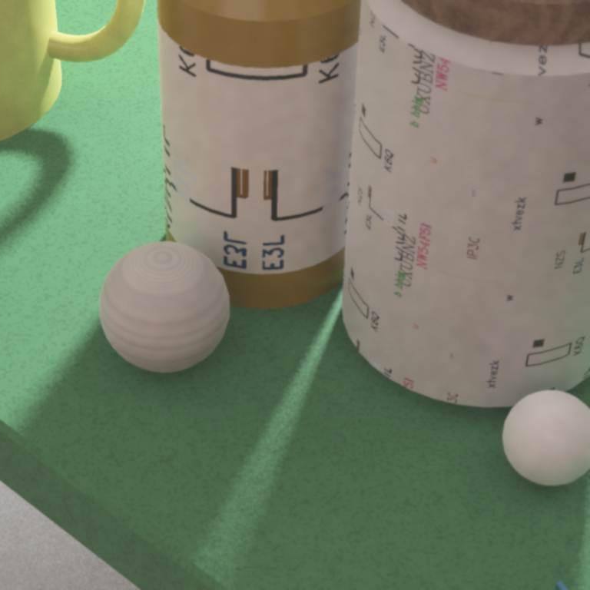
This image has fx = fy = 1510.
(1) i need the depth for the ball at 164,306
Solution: 440 millimetres, roughly.
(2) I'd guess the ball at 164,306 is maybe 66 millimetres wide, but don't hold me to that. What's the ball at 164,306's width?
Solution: Approximately 39 millimetres.
